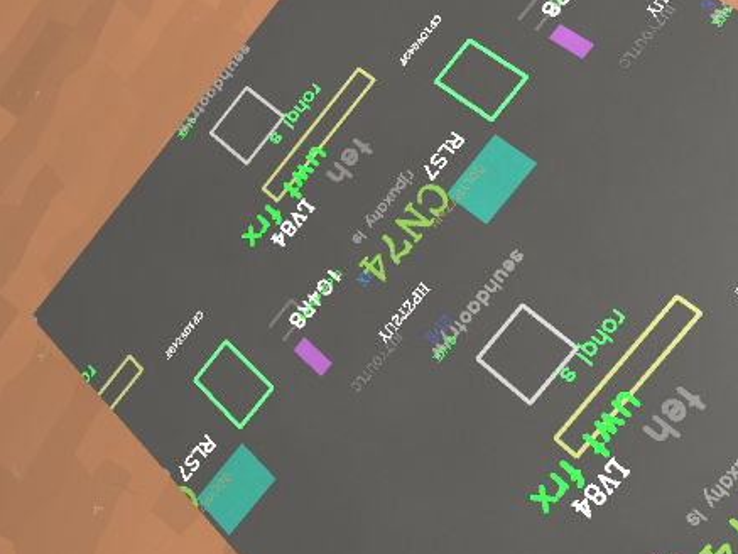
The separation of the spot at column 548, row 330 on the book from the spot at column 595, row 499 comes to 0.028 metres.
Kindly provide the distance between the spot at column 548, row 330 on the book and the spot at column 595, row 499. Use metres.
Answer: 0.028
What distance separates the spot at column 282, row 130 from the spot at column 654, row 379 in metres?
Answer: 0.084
